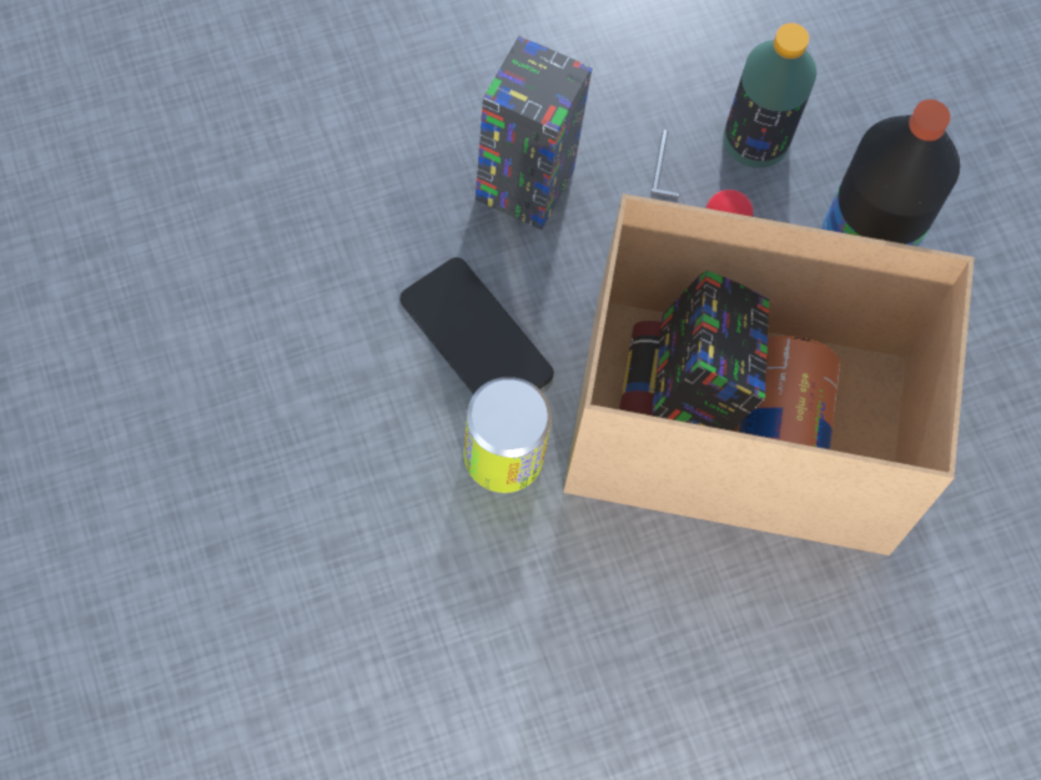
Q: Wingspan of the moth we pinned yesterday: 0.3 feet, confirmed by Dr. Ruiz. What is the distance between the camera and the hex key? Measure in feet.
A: approximately 6.1 feet
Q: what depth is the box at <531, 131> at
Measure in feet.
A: approximately 5.6 feet
